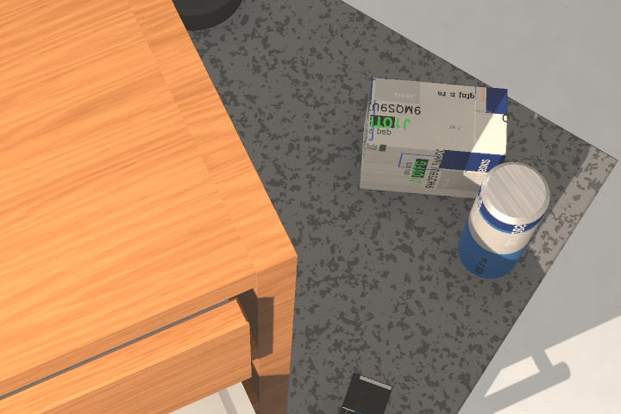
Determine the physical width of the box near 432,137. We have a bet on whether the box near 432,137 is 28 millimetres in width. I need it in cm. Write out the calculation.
Distance ≈ 101.1 cm
Edges: (364, 133), (505, 144)
Span in the image = √((505 - 364)² + (144 - 133)²) = 141 px
Focal length ≈ 1230 px
Real span = distance · span in the image / focal length = 101.1 · 141 / 1230 = 11.6 cm
